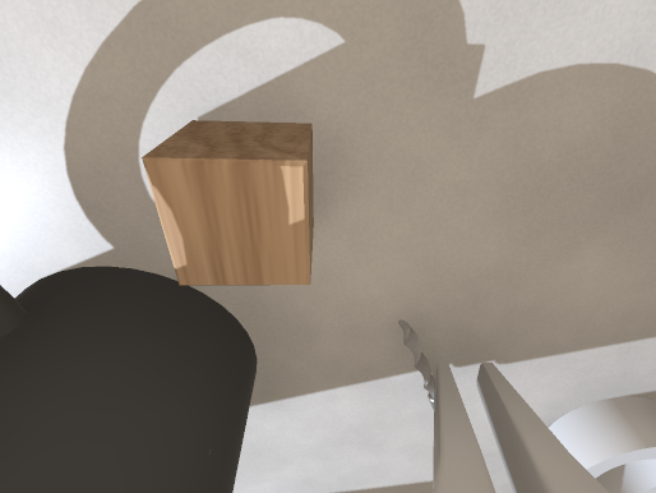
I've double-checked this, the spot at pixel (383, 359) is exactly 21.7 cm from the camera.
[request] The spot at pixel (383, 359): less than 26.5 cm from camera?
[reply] Yes.
